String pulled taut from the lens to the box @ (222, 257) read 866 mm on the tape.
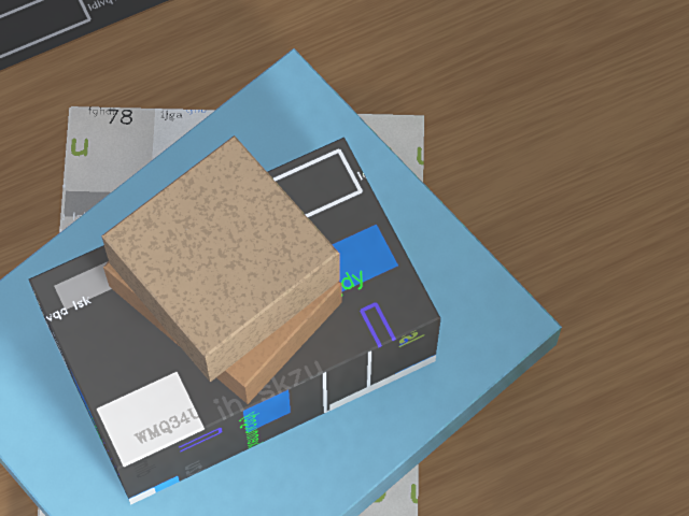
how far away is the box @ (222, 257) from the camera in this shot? 866 mm
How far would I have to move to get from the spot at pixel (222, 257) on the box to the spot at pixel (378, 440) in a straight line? 147 mm
